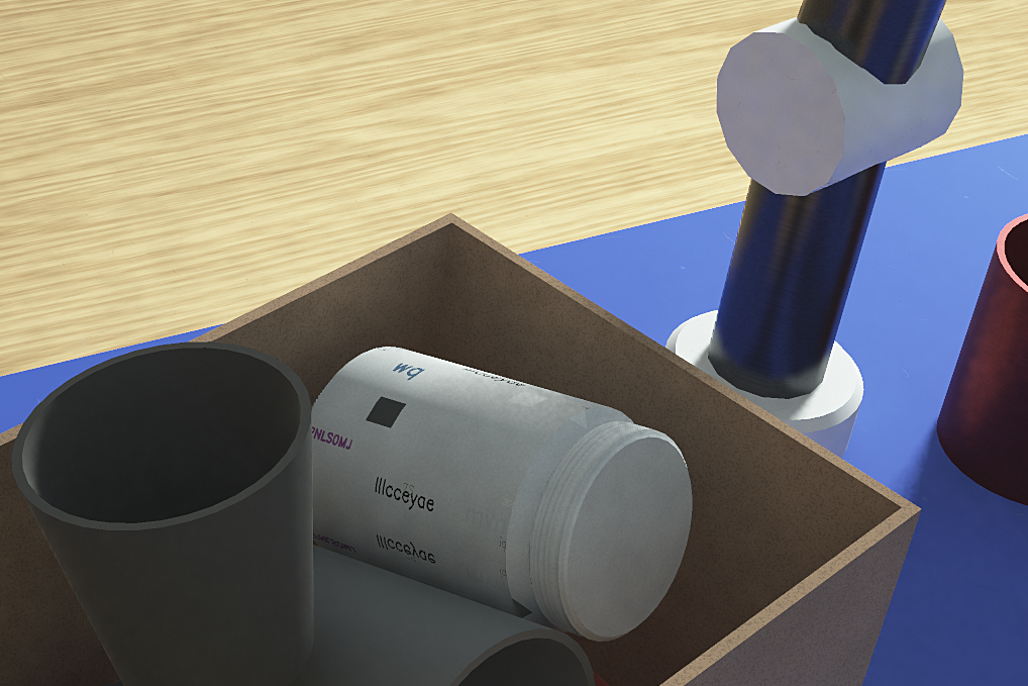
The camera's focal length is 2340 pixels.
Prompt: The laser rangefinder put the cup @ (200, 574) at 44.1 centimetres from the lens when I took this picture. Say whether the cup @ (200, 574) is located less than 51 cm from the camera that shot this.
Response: Yes

